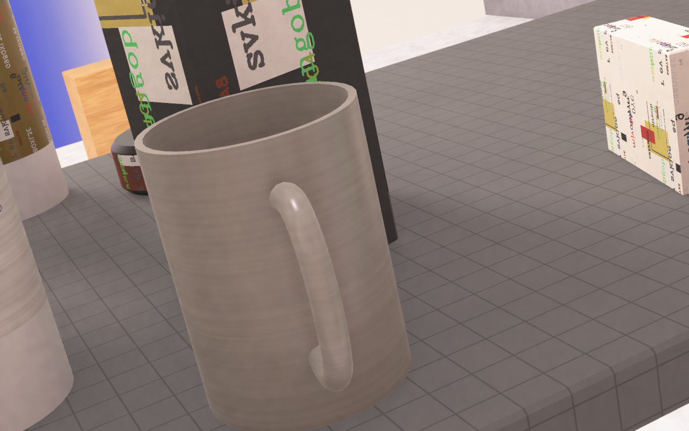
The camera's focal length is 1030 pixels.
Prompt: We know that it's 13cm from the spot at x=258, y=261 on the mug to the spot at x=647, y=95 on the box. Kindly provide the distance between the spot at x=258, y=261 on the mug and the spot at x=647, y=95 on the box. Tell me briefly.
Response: Straight line: 13cm.

